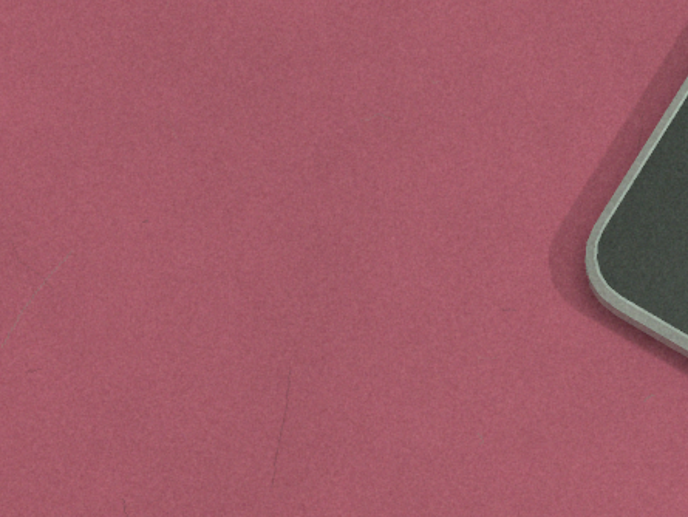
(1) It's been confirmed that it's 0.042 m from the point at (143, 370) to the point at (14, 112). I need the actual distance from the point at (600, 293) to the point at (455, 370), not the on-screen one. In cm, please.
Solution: 2.3
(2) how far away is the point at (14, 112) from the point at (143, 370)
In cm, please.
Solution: 4.2
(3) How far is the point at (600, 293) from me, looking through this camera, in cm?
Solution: 83.2
